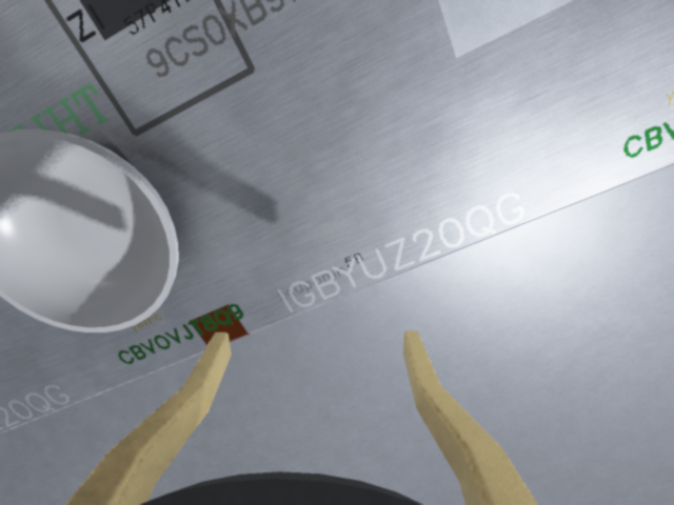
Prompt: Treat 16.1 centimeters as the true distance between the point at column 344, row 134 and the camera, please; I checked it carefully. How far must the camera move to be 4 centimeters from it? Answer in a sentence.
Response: It works out to 12.1 centimeters.

